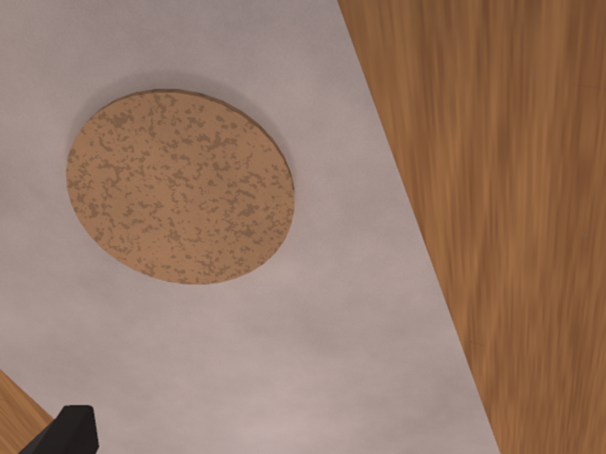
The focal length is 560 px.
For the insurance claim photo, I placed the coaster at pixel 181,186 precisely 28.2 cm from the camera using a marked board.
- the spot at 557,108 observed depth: 25.7 cm
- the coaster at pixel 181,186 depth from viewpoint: 28.2 cm
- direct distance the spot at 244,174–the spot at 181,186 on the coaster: 3.3 cm
